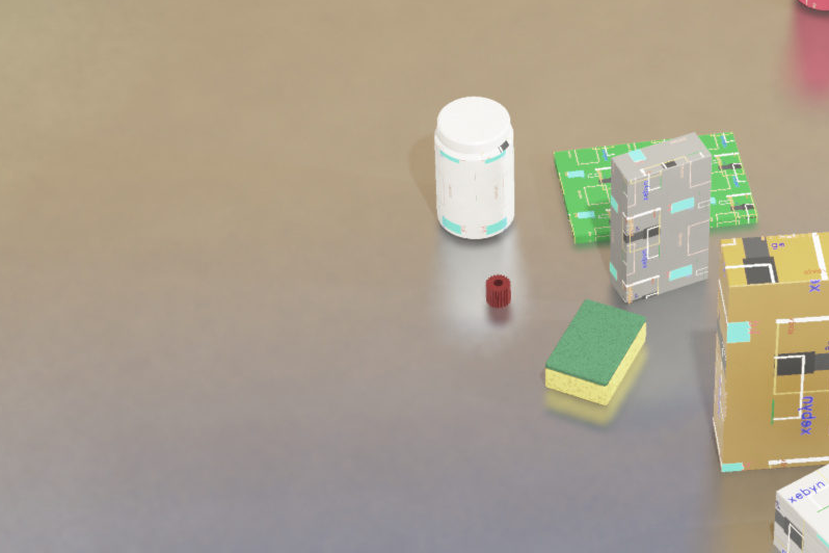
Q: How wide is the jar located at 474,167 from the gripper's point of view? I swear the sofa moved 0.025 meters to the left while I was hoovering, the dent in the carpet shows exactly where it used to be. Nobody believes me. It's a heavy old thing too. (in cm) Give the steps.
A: Distance: about 348.4 cm
Edge pixels: (435, 169), (513, 166)
Span in the image = sqrt((513 - 435)^2 + (169 - 166)^2) = 78 px
Focal length: about 3520 px
True span = distance * span in the image / focal length = 348.4 * 78 / 3520 = 7.7 cm
